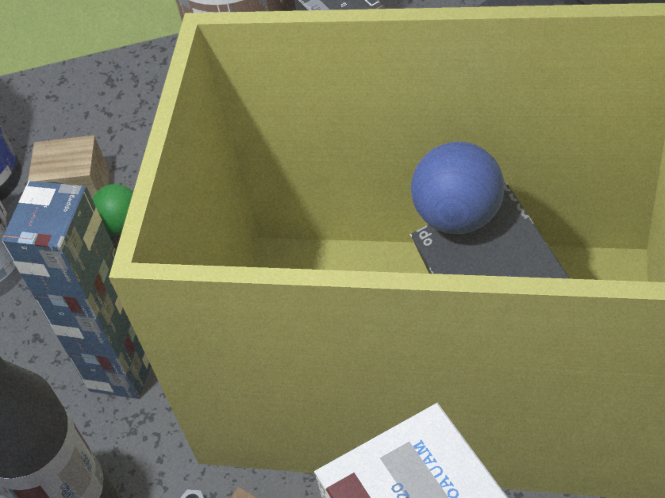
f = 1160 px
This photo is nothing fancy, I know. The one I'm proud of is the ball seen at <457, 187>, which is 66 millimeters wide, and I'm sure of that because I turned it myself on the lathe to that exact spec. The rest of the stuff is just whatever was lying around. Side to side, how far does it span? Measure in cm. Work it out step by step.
Actual size ≈ 6.6 cm, as given
Answer: 6.6 cm
